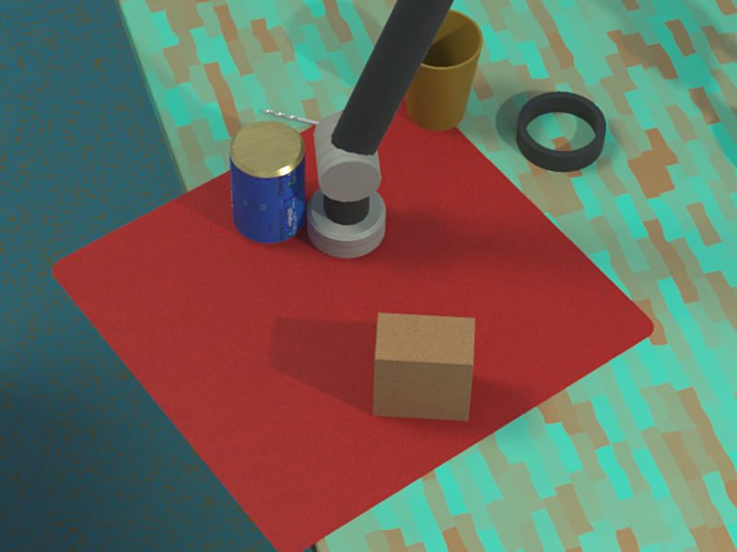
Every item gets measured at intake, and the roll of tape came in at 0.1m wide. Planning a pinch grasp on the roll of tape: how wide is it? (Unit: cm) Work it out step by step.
Physical span = 10.0 cm (as stated)
No estimate is needed, so the answer is 10.0 cm.
